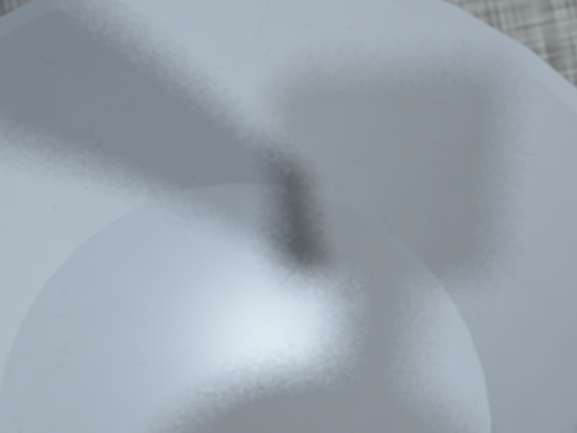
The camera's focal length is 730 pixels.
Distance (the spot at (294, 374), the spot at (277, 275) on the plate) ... 1.8 cm.
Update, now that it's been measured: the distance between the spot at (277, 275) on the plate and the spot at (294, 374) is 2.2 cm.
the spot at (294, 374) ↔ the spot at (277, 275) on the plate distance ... 2.2 cm.
